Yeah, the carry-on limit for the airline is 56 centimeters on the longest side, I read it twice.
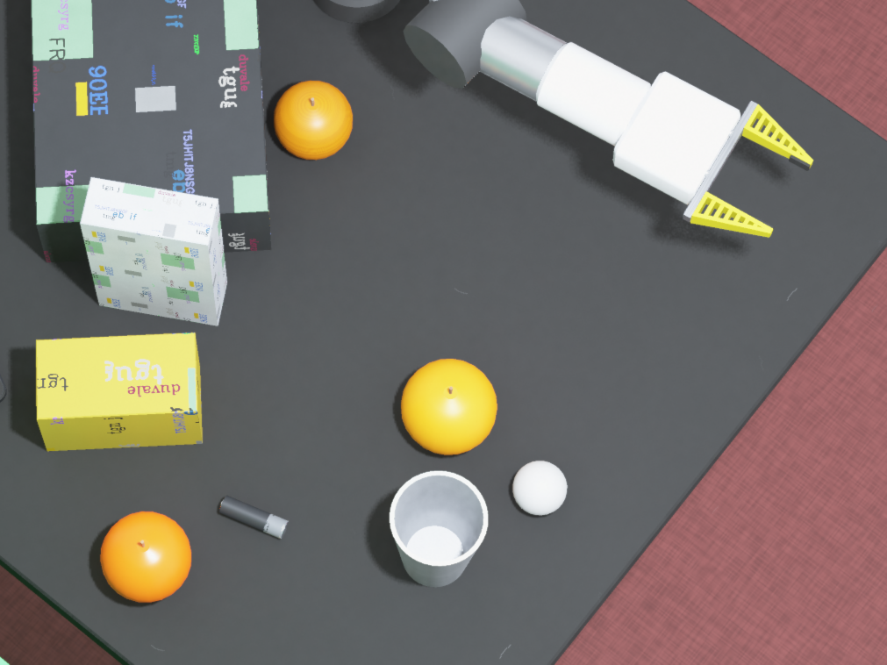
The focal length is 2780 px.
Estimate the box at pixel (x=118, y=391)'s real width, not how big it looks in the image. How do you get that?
Depth ≈ 200.1 cm
Endpoints: (36, 395), (200, 388)
Span in pixels = √((200 − 36)² + (395 − 388)²) = 164 px
Real span = depth × span in pixels / focal length = 200.1 × 164 / 2780 = 11.8 cm
